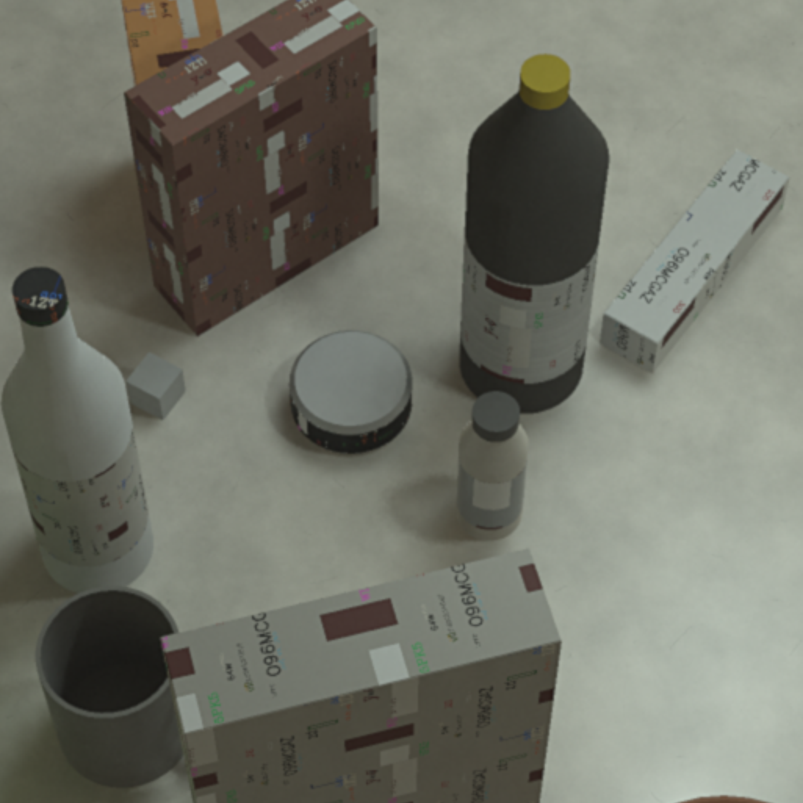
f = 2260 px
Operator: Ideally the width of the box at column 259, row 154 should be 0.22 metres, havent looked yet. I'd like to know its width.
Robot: 0.18 metres
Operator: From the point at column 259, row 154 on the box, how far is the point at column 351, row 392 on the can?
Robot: 0.18 metres
